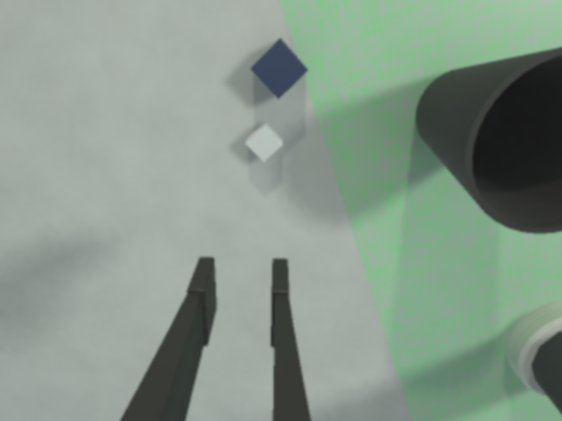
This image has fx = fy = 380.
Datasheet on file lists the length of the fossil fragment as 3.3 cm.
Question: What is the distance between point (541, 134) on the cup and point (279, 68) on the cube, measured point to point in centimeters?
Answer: 15.7 cm.

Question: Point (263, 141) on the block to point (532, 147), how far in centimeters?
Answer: 16.2 cm.

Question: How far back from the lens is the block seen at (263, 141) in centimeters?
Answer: 24.5 cm.

